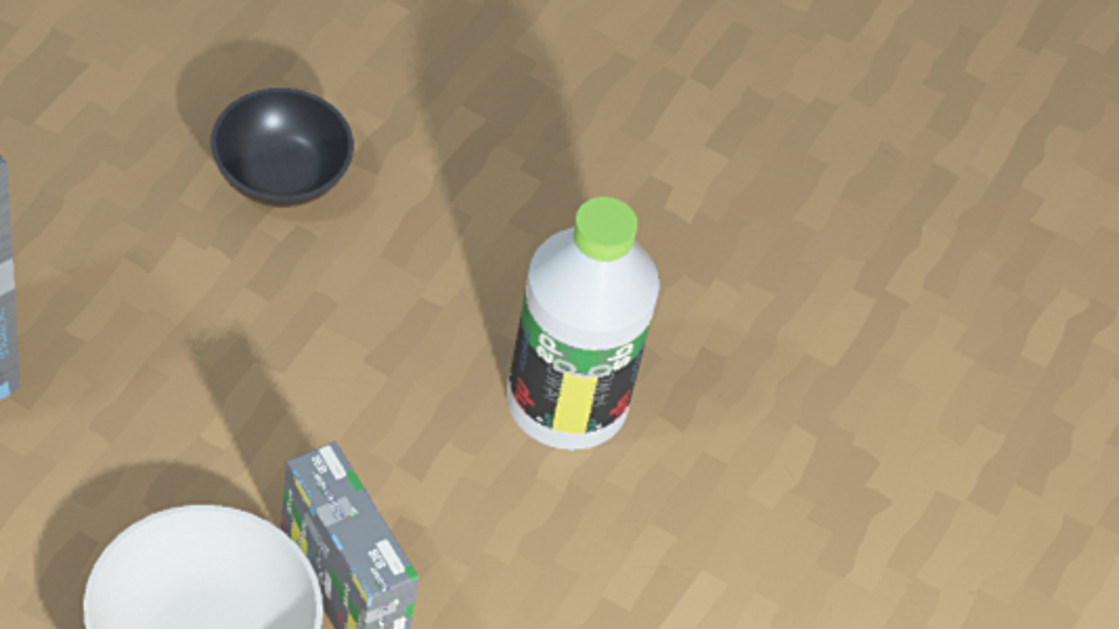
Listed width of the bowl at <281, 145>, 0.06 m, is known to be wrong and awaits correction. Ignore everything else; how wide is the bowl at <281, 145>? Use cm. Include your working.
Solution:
Distance: about 159.9 cm
Opposite edges: (237, 101), (327, 191)
Size in pixels = sqrt((327 - 237)^2 + (191 - 101)^2) = 127 px
Focal length: about 2860 px
Actual size = distance * size in pixels / focal length = 159.9 * 127 / 2860 = 7.1 cm
